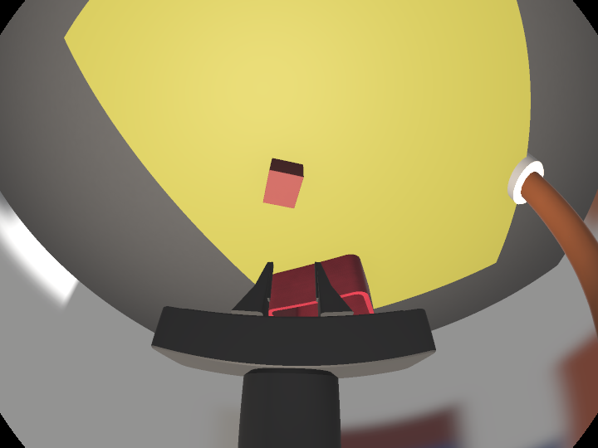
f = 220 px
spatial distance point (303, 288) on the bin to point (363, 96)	0.279 metres
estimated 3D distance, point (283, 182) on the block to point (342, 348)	0.175 metres
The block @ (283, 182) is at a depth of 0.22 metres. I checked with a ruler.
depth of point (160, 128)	0.198 metres
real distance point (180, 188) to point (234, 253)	0.134 metres
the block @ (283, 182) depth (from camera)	0.22 metres
